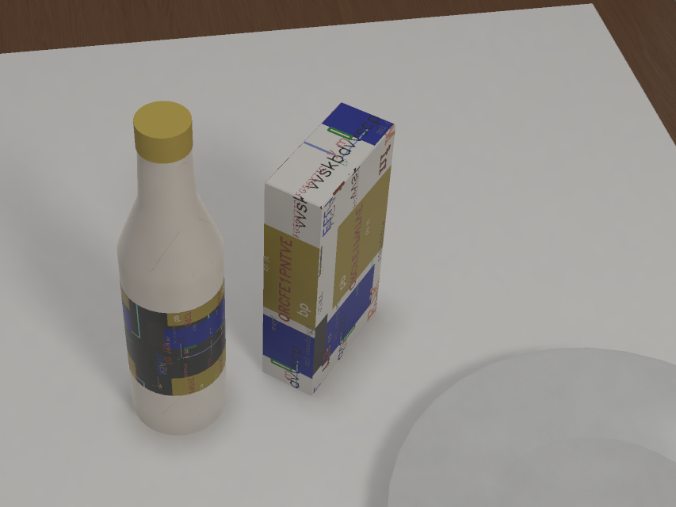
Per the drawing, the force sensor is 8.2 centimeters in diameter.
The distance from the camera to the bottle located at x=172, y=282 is 70.7 centimeters.
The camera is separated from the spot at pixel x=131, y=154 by 98.7 centimeters.
